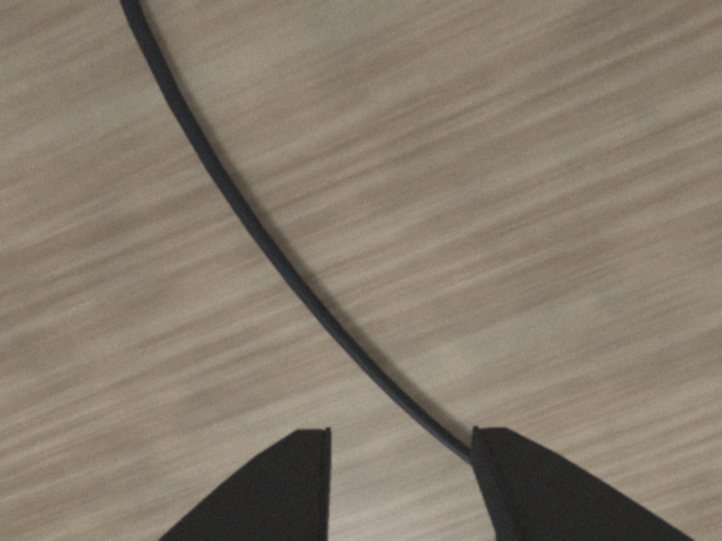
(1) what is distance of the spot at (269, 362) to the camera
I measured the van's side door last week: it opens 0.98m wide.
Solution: It's 0.211m away.
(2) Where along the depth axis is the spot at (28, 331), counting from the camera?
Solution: 0.204m from the camera.
